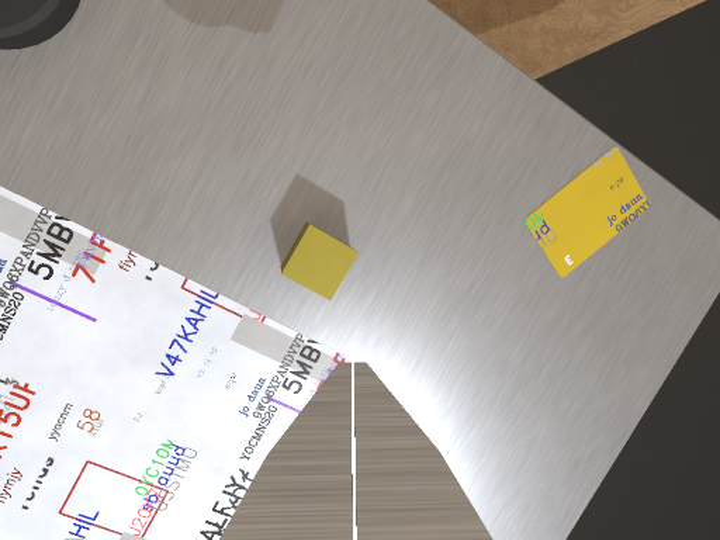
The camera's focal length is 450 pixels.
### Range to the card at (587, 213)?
32.2 centimeters.

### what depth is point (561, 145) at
31.2 centimeters.

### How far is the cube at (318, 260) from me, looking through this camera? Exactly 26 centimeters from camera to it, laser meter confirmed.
26 centimeters.

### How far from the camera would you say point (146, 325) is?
28 centimeters.

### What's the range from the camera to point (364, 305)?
30.4 centimeters.

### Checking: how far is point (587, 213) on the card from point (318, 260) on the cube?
19.9 centimeters.

